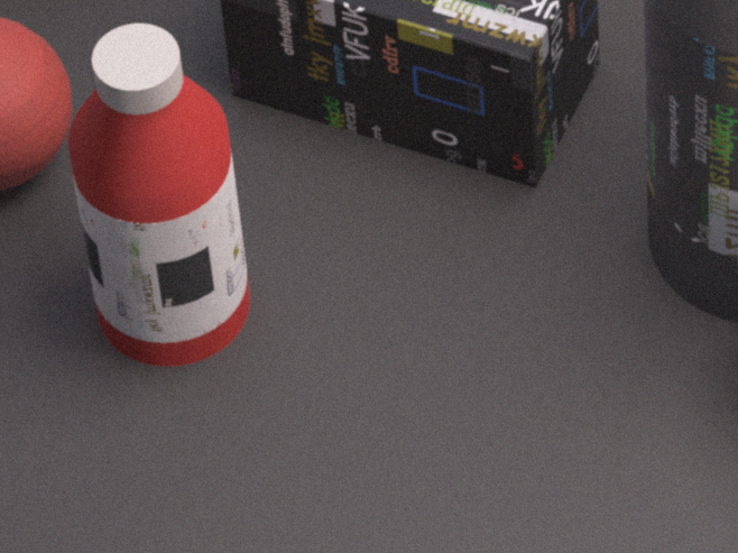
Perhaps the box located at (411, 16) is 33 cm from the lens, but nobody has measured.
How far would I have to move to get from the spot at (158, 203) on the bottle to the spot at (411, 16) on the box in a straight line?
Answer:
Approximately 13 cm.
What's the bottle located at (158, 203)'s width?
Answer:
Approximately 6 cm.
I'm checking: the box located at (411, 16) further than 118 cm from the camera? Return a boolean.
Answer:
True
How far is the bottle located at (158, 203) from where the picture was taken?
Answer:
Approximately 159 cm.
